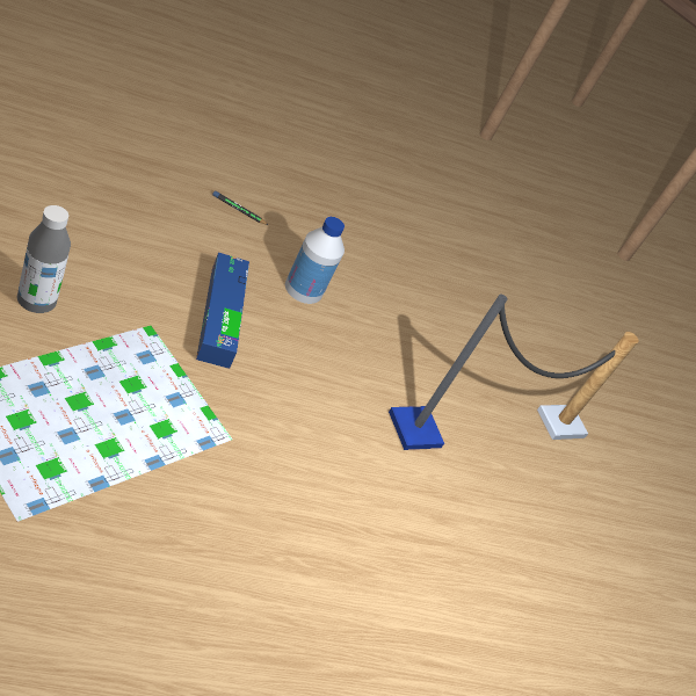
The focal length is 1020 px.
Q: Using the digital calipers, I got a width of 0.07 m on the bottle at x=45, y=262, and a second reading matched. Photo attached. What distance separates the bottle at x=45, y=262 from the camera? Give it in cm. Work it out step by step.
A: True span ~ 7.0 cm (given)
Edges: (26, 254), (65, 263)
Apparent span = sqrt((65 - 26)**2 + (263 - 254)**2) = 40 px
Depth = focal length * true span / apparent span = 1020 * 7.0 / 40 = 178.5 cm
